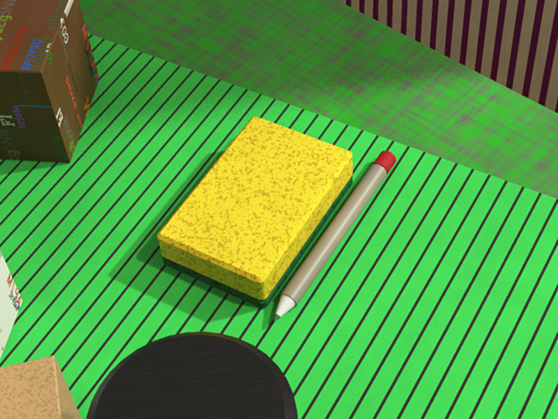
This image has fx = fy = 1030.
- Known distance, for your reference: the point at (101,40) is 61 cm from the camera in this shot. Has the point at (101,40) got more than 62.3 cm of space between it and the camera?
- No.
